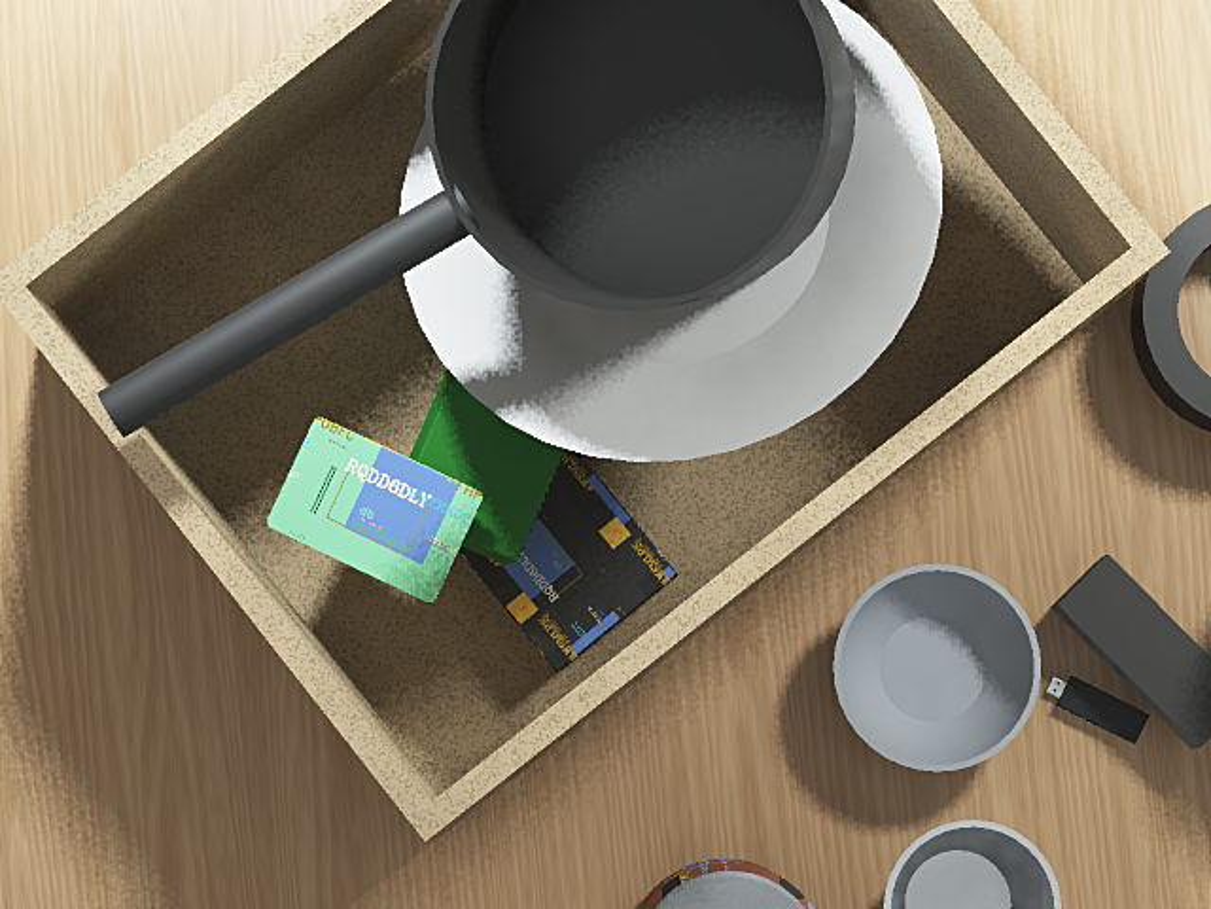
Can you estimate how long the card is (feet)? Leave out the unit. 0.3
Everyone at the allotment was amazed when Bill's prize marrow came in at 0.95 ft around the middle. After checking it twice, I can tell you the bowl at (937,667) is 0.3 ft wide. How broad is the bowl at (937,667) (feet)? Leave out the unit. 0.3
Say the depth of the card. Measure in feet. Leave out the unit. 6.3
